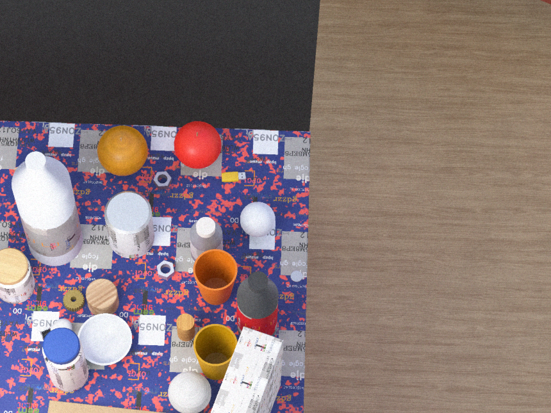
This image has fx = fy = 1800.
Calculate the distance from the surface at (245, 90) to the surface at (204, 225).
2.1 feet

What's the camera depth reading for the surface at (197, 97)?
11.2 feet

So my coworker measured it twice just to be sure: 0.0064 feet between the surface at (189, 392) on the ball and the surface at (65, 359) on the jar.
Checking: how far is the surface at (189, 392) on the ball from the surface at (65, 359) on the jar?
0.0064 feet can't be right. It looks like about 0.7 feet.

